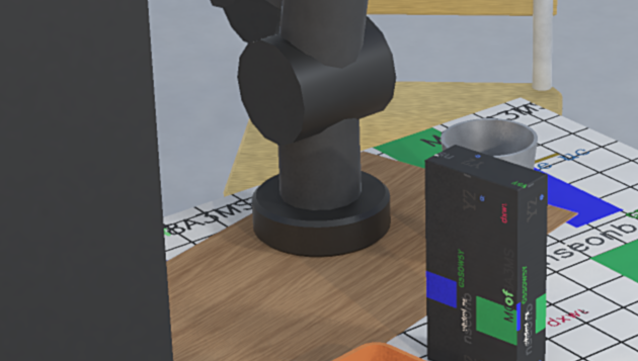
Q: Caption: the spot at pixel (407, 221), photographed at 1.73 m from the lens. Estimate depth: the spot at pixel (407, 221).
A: 1.73 m.
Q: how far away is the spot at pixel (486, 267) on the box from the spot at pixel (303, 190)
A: Around 0.26 m.
